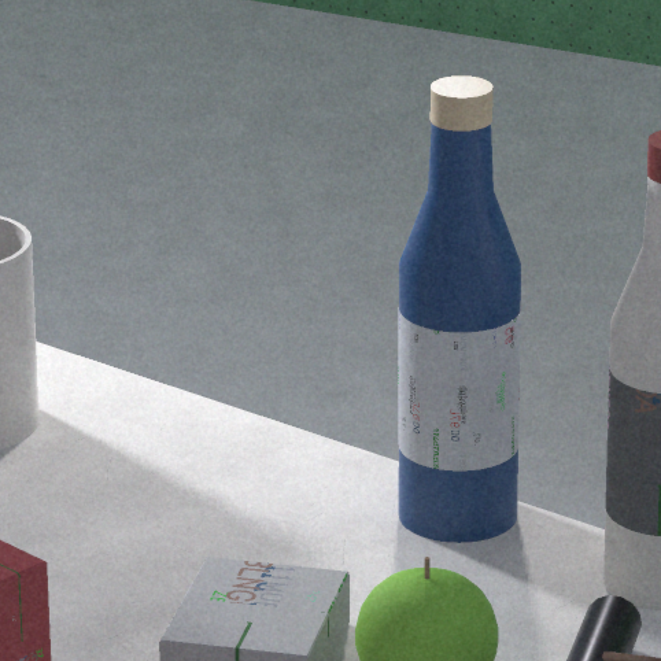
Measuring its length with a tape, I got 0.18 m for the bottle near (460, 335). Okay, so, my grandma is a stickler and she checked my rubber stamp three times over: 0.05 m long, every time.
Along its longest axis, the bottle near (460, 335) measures 0.18 m.
